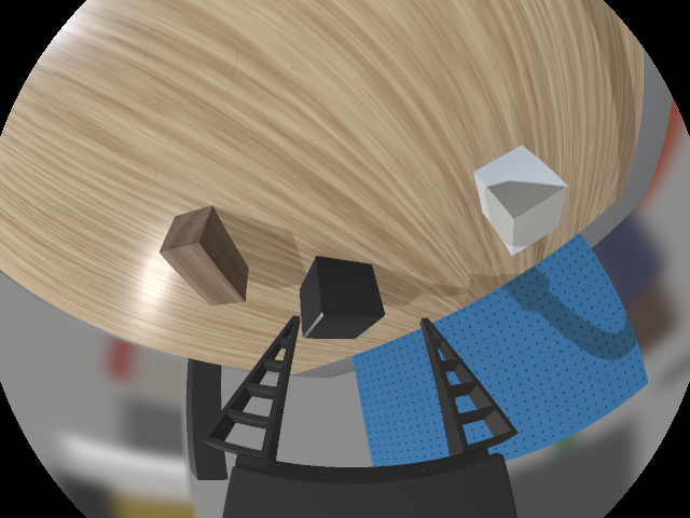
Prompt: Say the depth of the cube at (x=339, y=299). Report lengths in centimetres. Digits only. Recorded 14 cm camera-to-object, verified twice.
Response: 14

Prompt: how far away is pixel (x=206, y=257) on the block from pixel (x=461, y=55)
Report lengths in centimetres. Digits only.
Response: 15.4

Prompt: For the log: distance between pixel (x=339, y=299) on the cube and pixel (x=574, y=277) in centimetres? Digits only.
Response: 58.2

